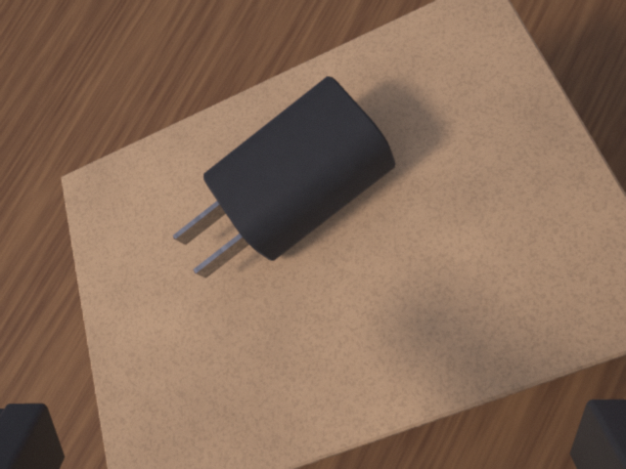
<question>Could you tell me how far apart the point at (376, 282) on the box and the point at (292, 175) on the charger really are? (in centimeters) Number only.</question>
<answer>3.8</answer>
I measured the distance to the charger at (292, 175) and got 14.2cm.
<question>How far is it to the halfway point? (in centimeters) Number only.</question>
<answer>7.1</answer>
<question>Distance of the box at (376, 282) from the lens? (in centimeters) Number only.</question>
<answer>15.3</answer>
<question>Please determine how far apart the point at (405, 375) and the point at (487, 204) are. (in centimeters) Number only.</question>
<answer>5.1</answer>
